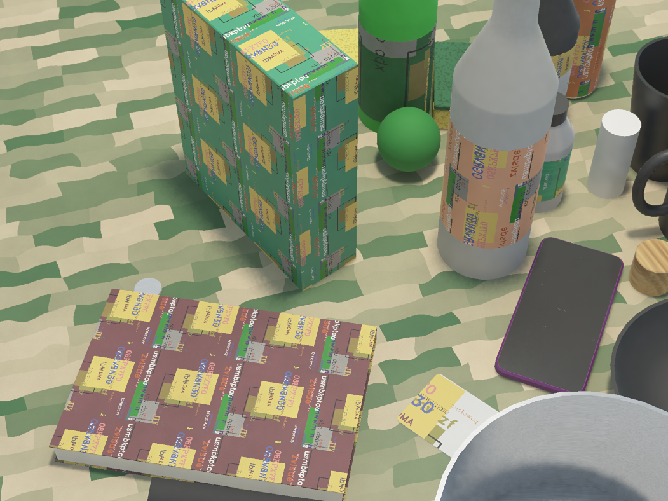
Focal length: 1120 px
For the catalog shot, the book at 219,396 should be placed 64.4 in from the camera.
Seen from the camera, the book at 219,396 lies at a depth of 32.7 in.
